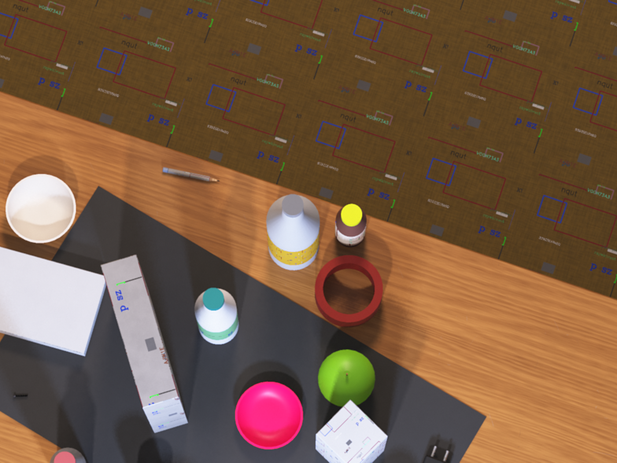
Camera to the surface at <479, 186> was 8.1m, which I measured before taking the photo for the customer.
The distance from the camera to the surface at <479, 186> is 8.1m.
